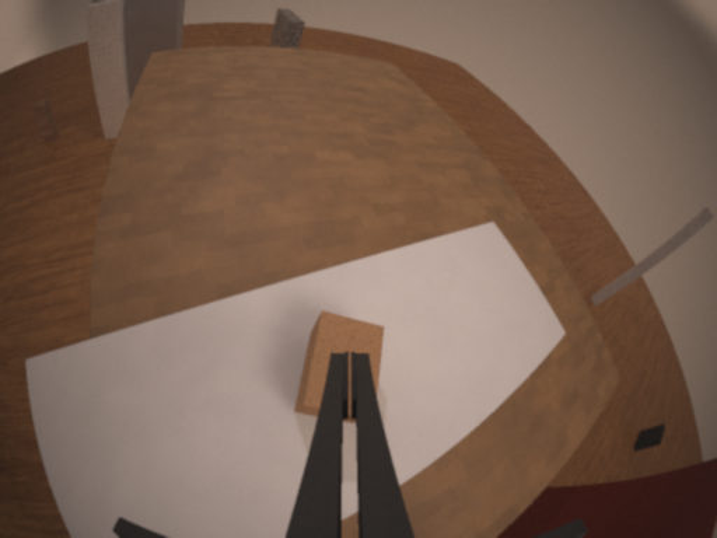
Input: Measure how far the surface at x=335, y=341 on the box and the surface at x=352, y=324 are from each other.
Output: 2 cm or so.
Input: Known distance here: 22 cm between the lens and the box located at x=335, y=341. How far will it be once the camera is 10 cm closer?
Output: That comes to 12 cm.
